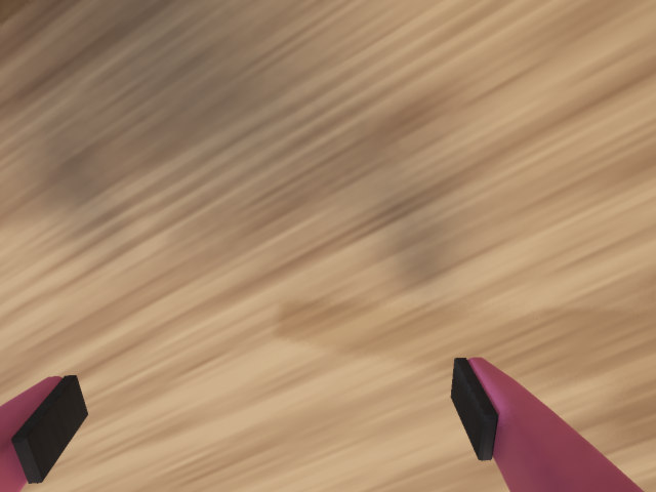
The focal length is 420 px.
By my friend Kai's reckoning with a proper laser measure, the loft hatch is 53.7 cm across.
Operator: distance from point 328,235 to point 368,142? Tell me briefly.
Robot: I'd say 2.3 cm.
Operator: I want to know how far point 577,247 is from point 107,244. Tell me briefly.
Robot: Straight line: 11.1 cm.
